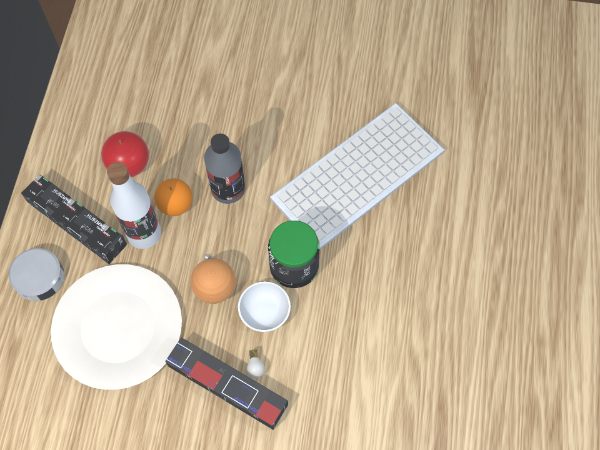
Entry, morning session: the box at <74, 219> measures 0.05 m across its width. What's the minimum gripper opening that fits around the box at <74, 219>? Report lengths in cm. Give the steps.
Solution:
Real size ~ 5.0 cm (given)
So the width is 5.0 cm.
